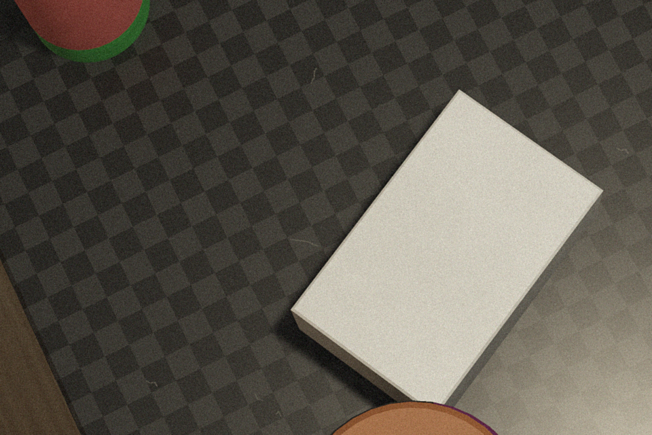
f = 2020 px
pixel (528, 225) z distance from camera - 0.664 meters
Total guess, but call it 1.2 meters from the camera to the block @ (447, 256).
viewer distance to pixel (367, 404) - 0.694 meters
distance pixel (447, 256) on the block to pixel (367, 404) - 0.065 meters
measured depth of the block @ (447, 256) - 0.663 meters
